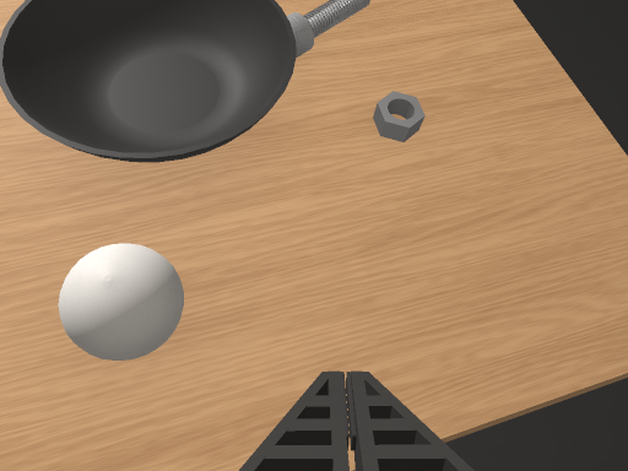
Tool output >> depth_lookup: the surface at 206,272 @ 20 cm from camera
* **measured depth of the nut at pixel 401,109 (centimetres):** 25
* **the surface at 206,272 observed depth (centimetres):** 20
